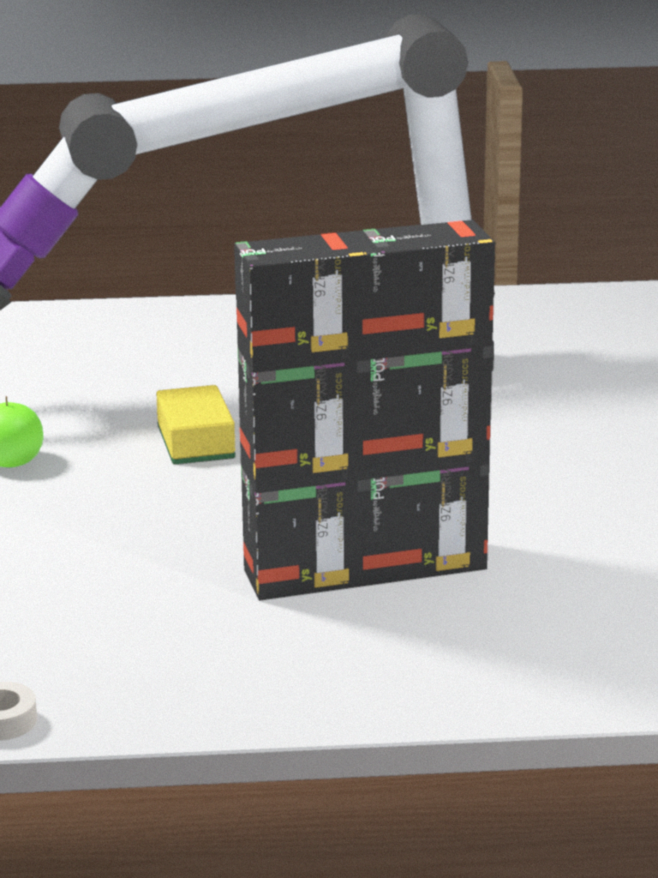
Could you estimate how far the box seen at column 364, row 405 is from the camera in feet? About 6 ft
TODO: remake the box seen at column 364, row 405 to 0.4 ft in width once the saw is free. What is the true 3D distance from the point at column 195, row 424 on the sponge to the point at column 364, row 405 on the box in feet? About 1.1 ft
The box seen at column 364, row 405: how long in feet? About 1 ft
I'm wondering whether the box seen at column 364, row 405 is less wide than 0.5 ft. No
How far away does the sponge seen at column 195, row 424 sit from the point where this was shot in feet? About 6.9 ft
